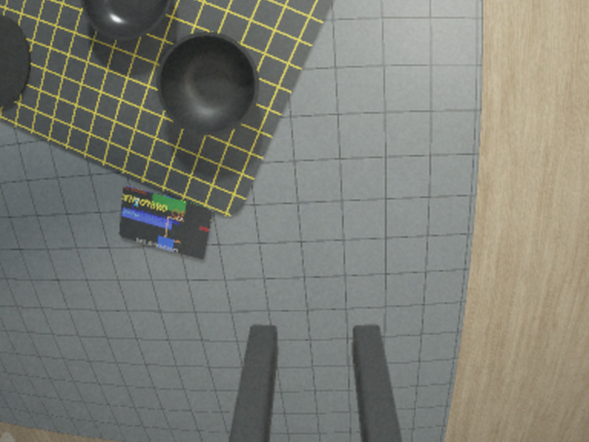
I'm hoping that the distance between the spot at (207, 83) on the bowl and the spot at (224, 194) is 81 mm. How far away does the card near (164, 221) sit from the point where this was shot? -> 426 mm
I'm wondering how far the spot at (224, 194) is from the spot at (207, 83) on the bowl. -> 97 mm
